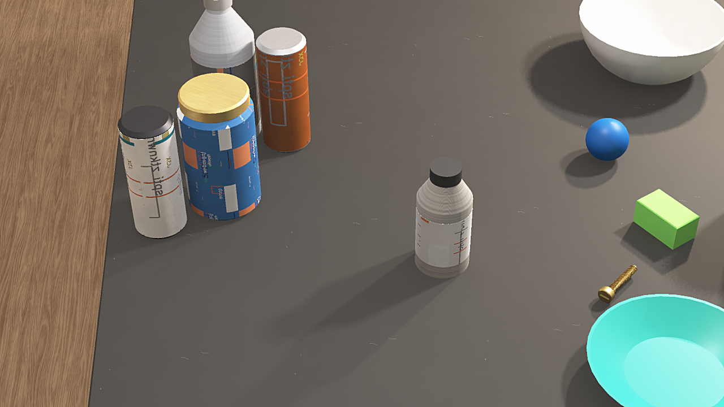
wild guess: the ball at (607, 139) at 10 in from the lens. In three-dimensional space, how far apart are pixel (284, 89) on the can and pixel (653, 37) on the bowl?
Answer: ~19.8 in
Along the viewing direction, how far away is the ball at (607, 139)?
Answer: ~49.2 in
